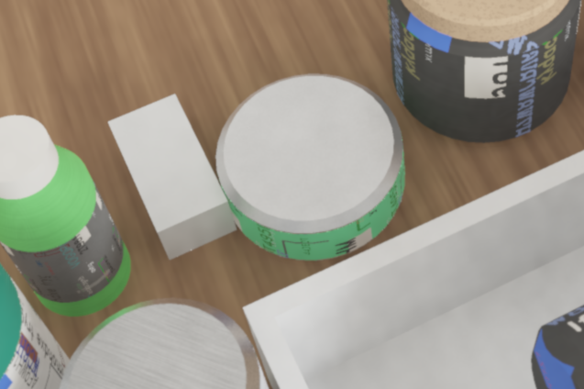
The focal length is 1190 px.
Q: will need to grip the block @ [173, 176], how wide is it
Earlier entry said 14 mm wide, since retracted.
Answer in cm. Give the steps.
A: Distance from the camera ≈ 54.1 cm
Opposite edges: (138, 190), (206, 160)
Apparent size = √((206 - 138)² + (190 - 160)²) = 74 px
Actual size = distance from the camera · apparent size / focal length = 54.1 · 74 / 1190 = 3.4 cm
